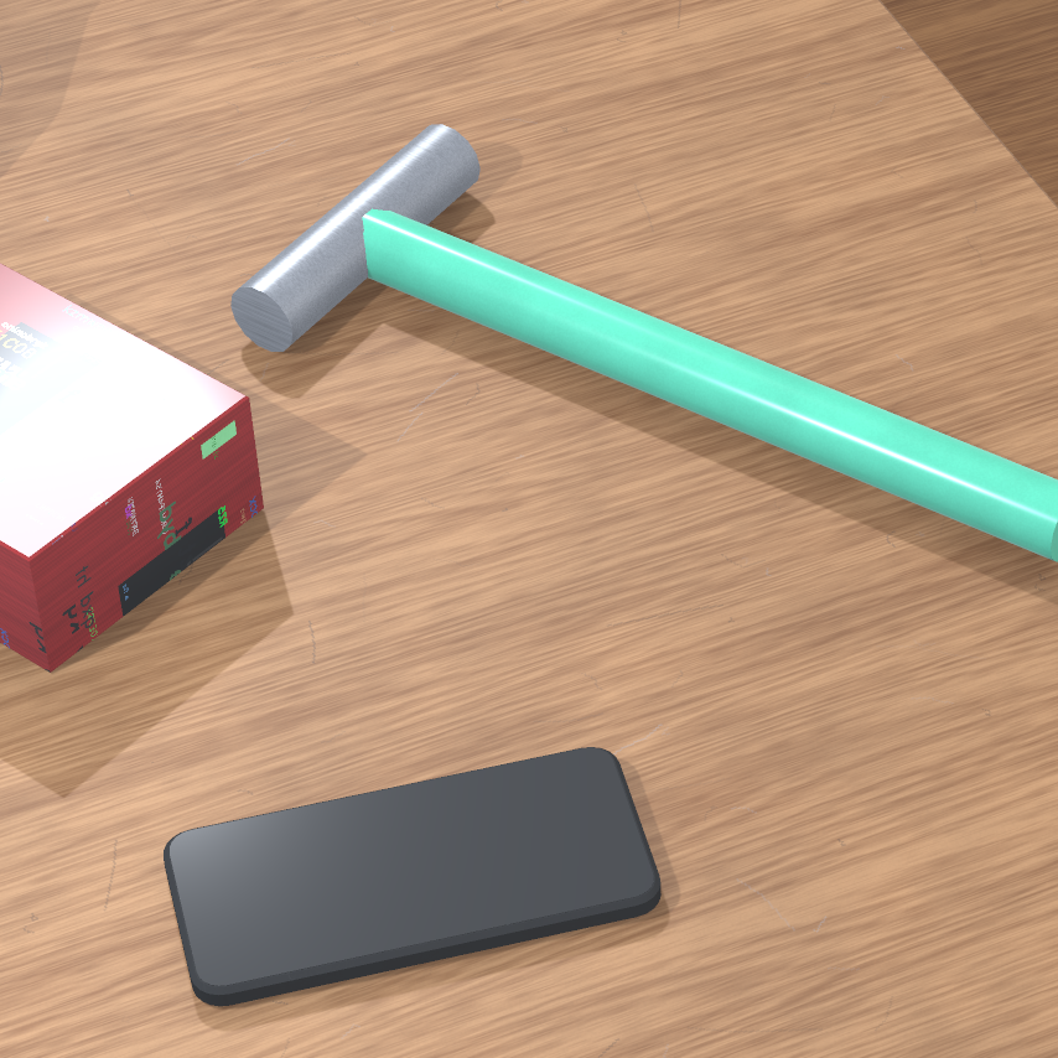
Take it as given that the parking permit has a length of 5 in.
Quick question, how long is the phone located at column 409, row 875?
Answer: 5.5 in
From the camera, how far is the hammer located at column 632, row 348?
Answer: 52.2 in
